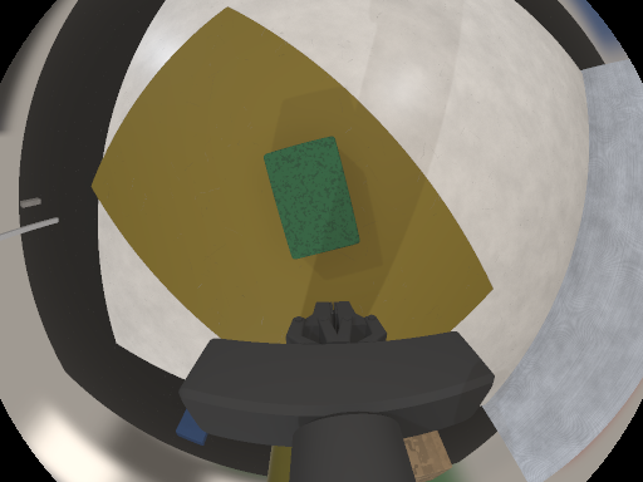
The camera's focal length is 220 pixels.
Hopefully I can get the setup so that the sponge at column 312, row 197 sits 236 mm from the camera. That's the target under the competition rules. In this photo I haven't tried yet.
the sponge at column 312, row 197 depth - 206 mm.
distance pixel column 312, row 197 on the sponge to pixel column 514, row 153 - 302 mm.
